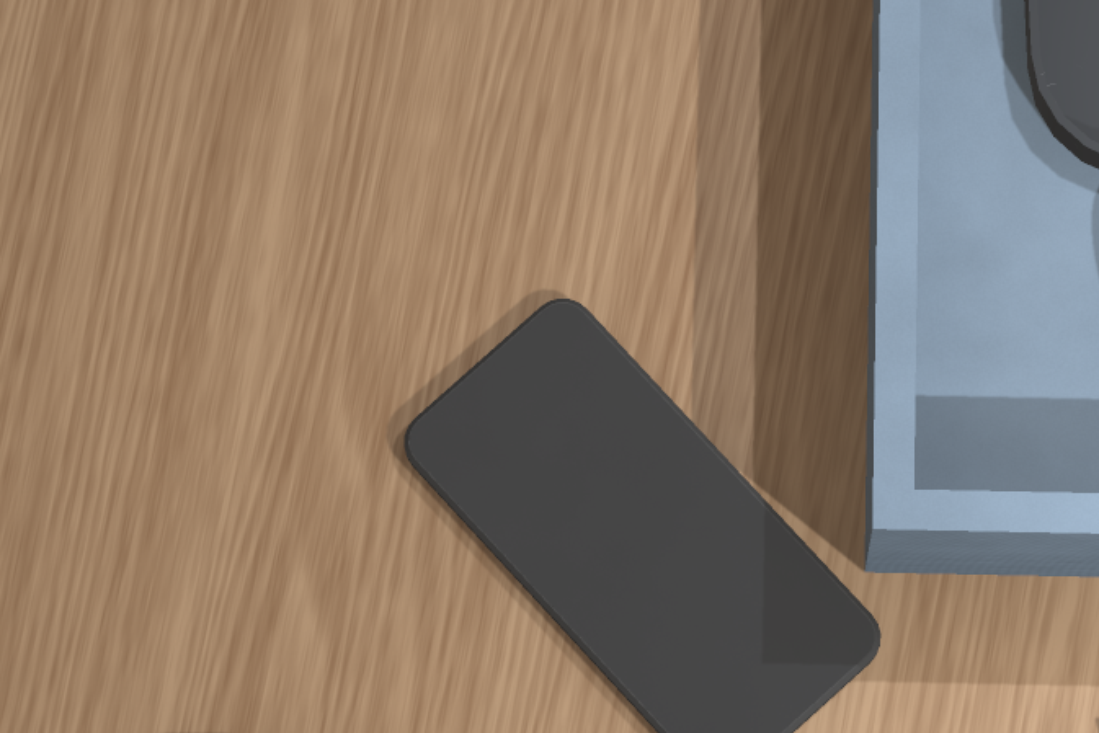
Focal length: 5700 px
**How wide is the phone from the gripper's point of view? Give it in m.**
approximately 0.07 m

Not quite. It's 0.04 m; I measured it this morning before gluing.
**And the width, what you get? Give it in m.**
0.04 m

